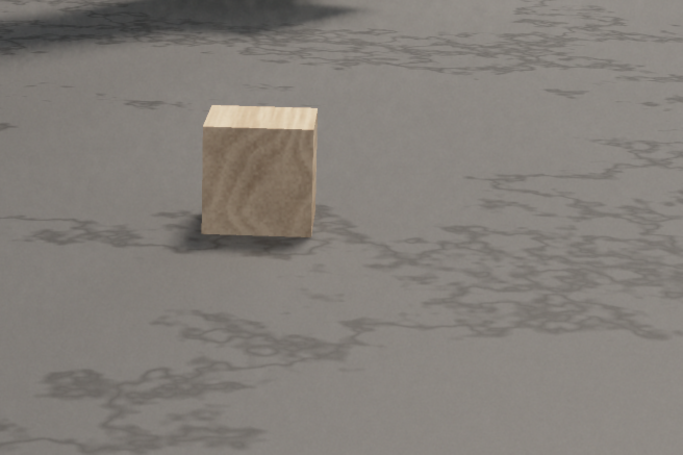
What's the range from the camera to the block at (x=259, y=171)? 427 millimeters
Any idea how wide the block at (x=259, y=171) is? 22 millimeters
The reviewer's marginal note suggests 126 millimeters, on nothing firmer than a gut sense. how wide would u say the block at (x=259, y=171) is 22 millimeters
